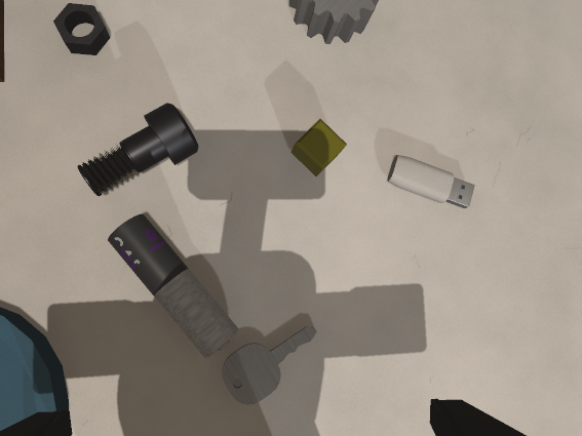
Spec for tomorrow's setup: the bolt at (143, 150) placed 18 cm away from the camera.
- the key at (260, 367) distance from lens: 20.9 cm.
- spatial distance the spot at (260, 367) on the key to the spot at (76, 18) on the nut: 18 cm.
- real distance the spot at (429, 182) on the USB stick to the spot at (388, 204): 2.2 cm.
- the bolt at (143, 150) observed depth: 20.1 cm.
